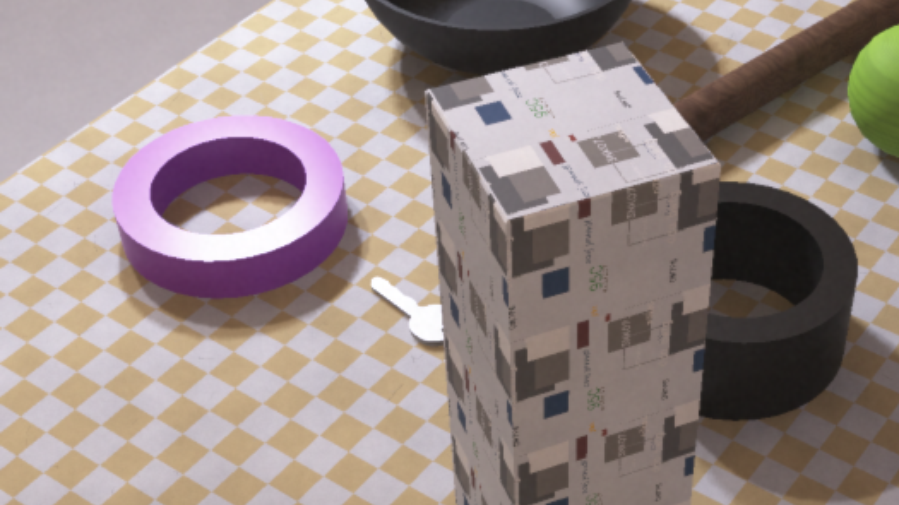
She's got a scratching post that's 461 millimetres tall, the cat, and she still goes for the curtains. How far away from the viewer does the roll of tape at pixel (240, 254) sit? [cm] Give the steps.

True size ≈ 10.8 cm
Edges: (117, 223), (344, 190)
Size in pixels = sqrt((344 - 117)^2 + (223 - 190)^2) = 229 px
Focal length ≈ 1560 px
Depth = focal length * true size / size in pixels = 1560 * 10.8 / 229 = 73.6 cm
